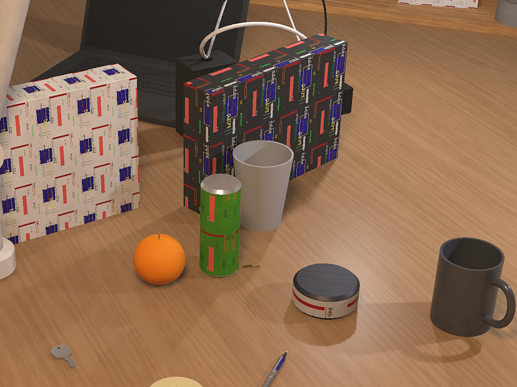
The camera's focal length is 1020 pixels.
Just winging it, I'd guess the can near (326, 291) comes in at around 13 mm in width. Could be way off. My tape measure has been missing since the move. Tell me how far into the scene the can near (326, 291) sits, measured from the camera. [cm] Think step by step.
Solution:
Actual size ≈ 8.2 cm
Endpoints: (292, 287), (358, 295)
Apparent size = √((358 − 292)² + (295 − 287)²) = 66 px
Distance = focal length × actual size / apparent size = 1020 × 8.2 / 66 = 126.7 cm
